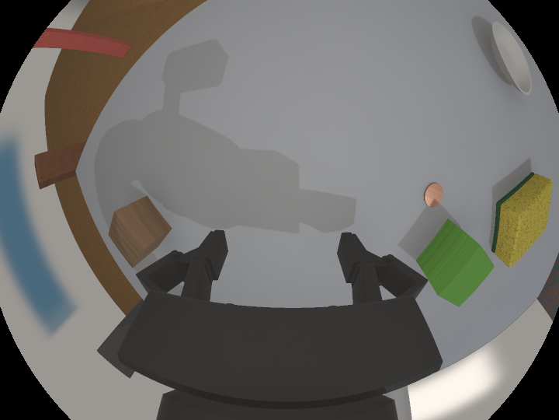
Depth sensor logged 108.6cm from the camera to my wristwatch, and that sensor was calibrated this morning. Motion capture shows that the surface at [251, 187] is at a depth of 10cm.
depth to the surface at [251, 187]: 10cm
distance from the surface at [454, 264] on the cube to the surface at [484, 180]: 6.7cm
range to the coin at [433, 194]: 8cm
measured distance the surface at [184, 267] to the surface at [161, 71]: 12.4cm
